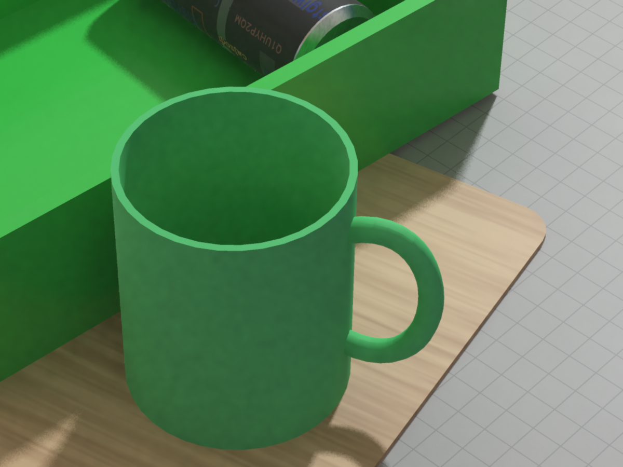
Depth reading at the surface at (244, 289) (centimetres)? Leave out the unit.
75.5
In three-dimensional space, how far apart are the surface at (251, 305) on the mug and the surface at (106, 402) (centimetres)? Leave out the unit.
10.2
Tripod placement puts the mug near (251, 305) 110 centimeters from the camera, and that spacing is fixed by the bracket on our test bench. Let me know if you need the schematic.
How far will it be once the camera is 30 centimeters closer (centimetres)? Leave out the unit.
80
